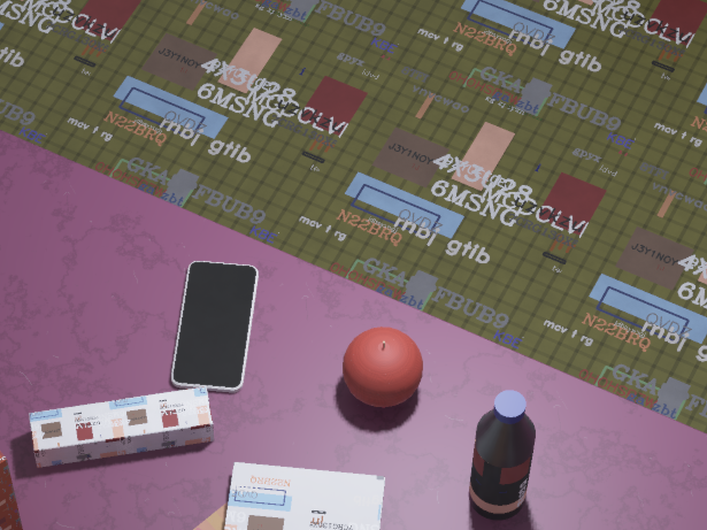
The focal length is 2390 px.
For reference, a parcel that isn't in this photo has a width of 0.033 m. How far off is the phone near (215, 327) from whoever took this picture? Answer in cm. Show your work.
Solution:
Physical size ≈ 7.6 cm
Edges: (180, 321), (250, 331)
Size in the image = √((250 − 180)² + (331 − 321)²) = 71 px
Distance from the camera = focal length × physical size / size in the image = 2390 × 7.6 / 71 = 255.8 cm
